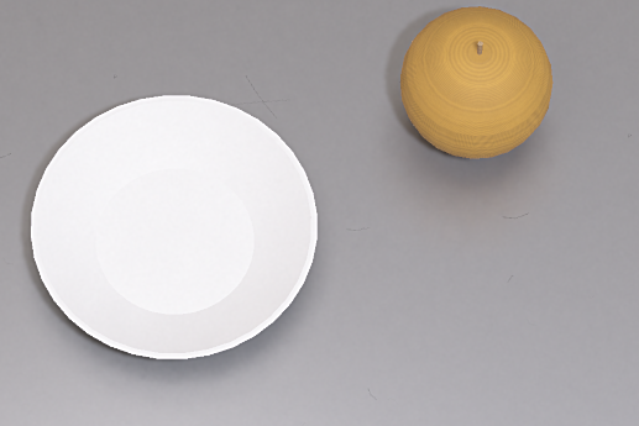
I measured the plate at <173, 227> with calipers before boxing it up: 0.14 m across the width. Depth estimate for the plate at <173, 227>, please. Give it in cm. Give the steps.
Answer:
Physical size = 14.0 cm (as stated)
Opposite edges: (31, 227), (317, 227)
Apparent size = 317 - 31 = 286 px
Focal length ~ 4220 px
Distance from the camera = focal length * physical size / apparent size = 4220 * 14.0 / 286 = 206.6 cm
